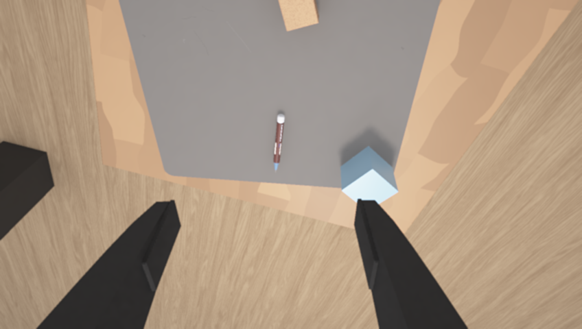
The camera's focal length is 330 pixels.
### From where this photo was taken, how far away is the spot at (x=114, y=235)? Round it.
around 187cm

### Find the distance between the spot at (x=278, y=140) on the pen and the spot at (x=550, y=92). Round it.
around 118cm

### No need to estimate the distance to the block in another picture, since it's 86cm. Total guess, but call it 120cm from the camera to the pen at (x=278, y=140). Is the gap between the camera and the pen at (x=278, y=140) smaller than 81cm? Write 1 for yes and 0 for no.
1

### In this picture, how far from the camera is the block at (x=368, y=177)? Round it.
around 43cm

